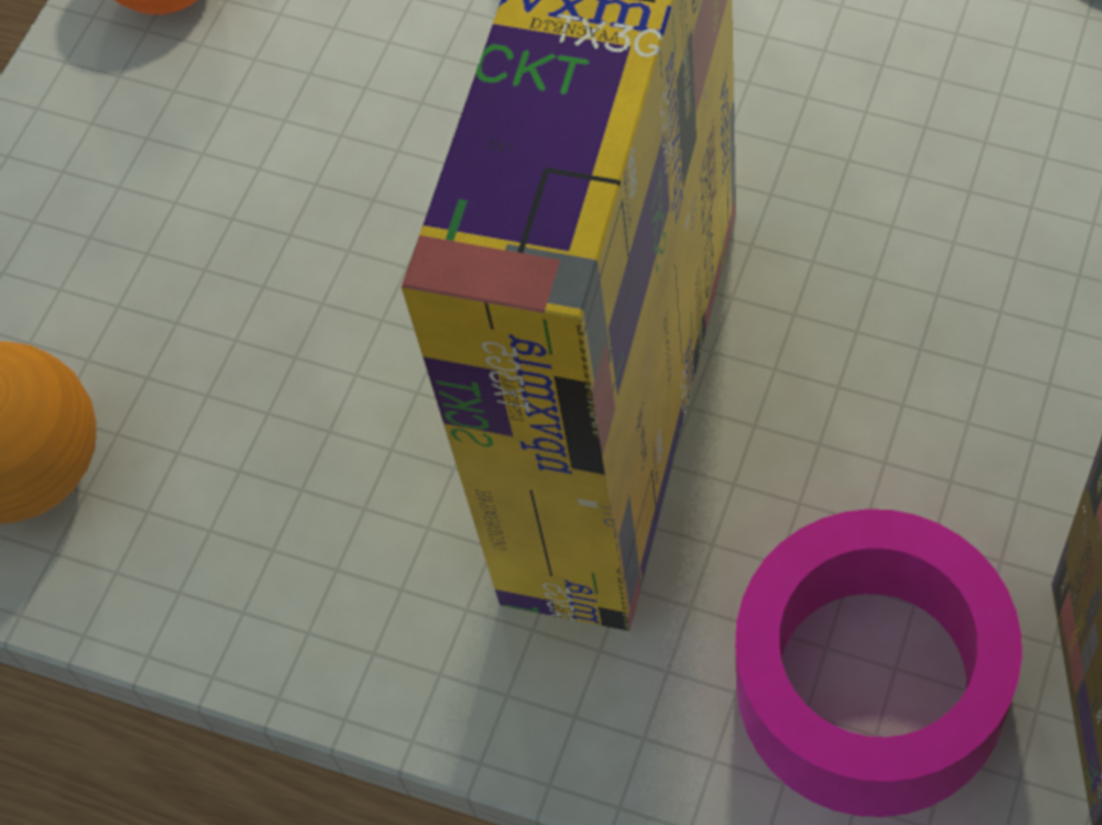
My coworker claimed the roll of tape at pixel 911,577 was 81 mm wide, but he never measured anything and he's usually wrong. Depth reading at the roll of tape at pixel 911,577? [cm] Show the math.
Actual span: about 10.8 cm
Edge pixels: (736, 662), (1020, 662)
Apparent span = 1020 - 736 = 284 px
Focal length: about 1950 px
Distance = focal length * actual span / apparent span = 1950 * 10.8 / 284 = 74.2 cm
